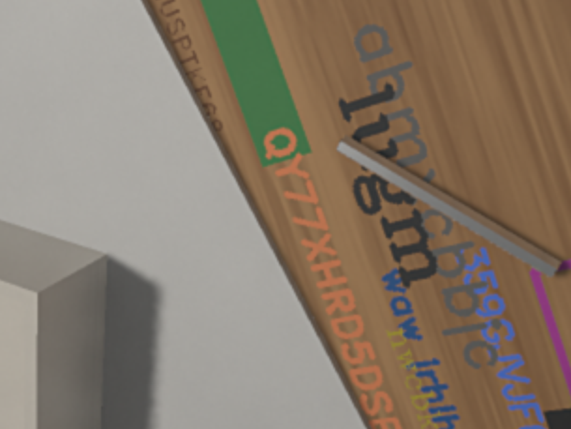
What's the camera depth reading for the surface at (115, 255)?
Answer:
Roughly 204mm.
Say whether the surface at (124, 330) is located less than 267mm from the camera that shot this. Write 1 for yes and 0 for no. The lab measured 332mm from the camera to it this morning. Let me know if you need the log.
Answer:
0.
